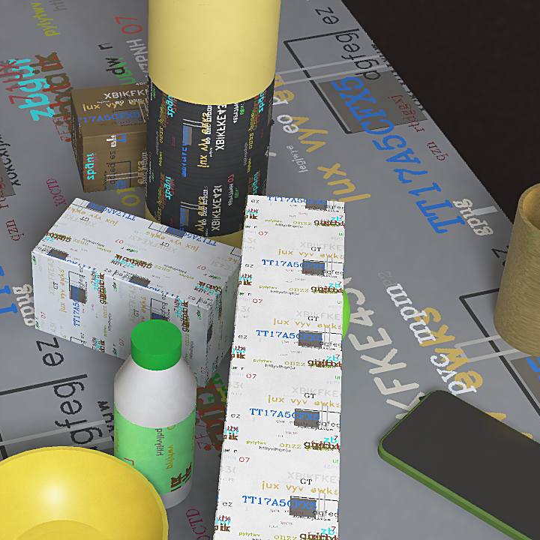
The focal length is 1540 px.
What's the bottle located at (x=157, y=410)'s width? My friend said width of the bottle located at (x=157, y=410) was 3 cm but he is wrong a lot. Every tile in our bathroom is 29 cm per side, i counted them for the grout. Around 5 cm, I'd say.
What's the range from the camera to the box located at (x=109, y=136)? Looks like 118 cm.
